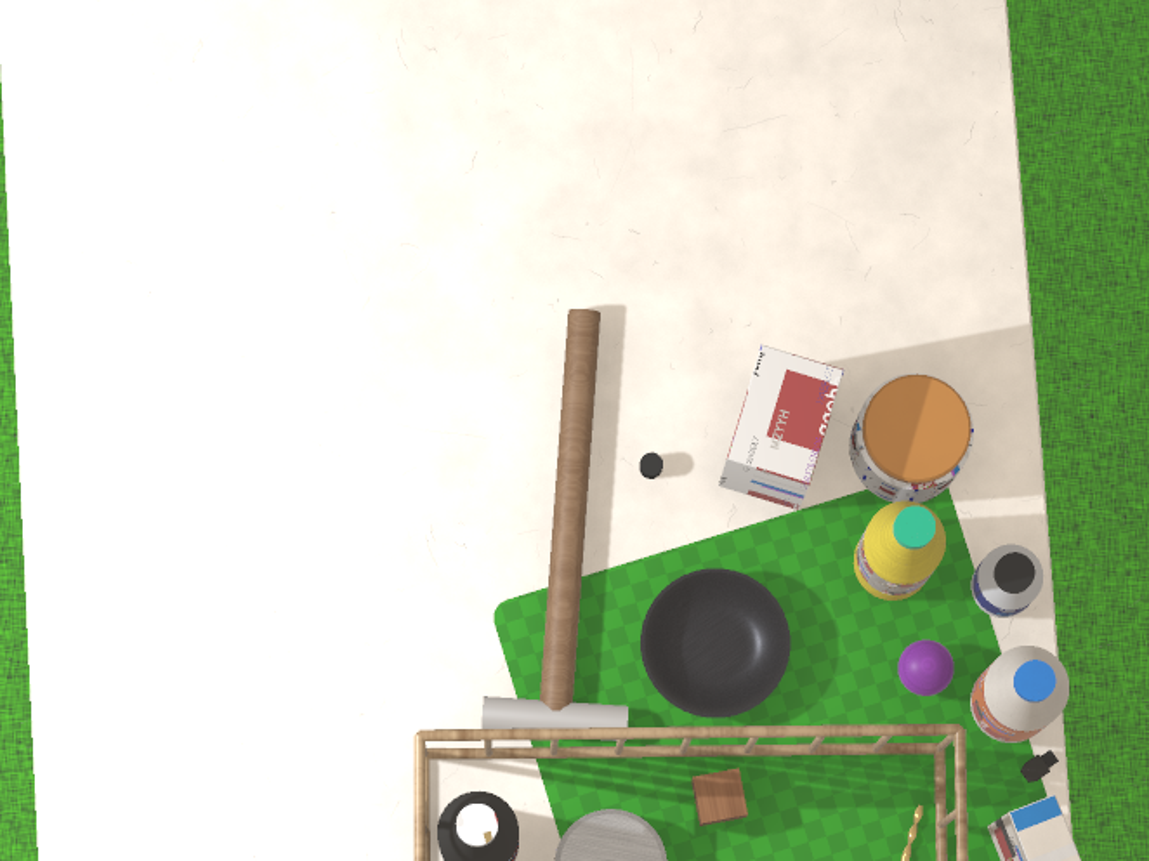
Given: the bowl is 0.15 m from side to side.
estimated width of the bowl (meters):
0.15
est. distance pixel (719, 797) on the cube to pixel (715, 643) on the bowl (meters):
0.17
